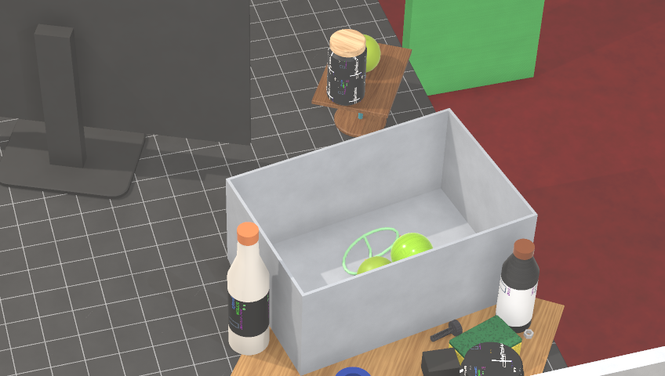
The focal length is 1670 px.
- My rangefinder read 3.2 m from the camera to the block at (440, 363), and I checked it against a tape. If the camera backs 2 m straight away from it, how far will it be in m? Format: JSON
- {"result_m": 5.2}
